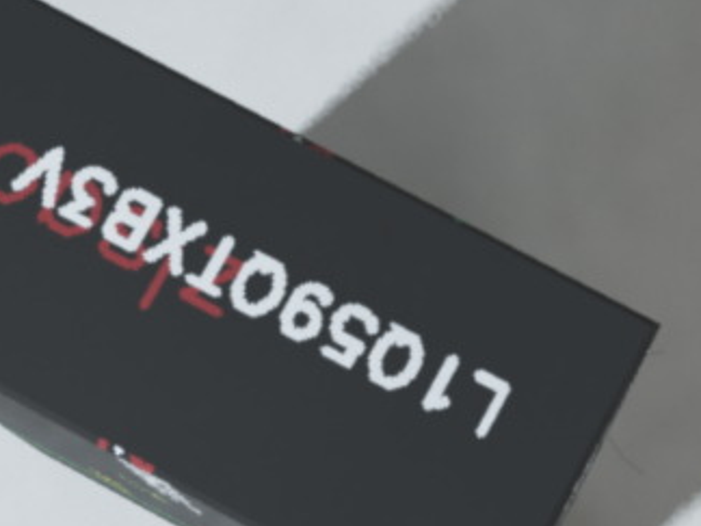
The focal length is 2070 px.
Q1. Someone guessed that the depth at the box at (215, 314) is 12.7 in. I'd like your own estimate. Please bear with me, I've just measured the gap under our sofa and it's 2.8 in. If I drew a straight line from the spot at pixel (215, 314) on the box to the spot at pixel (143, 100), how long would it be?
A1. roughly 1 in

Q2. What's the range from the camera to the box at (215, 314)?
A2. roughly 8.4 in

